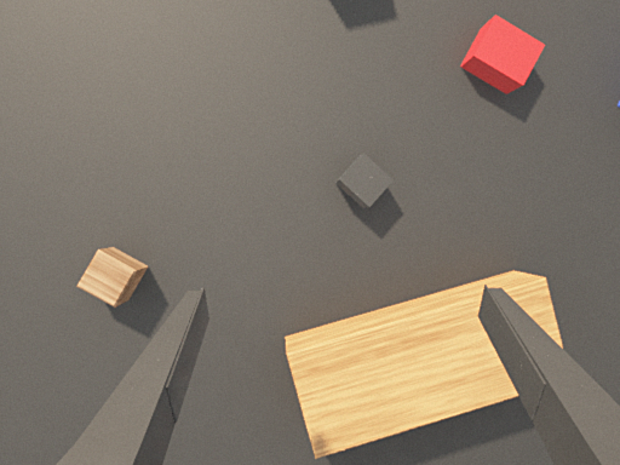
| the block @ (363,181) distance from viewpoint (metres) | 0.25 |
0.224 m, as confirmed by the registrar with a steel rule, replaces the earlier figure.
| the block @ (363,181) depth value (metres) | 0.224 |
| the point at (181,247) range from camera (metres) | 0.235 |
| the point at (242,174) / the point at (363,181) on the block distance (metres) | 0.066 |
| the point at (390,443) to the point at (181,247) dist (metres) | 0.162 |
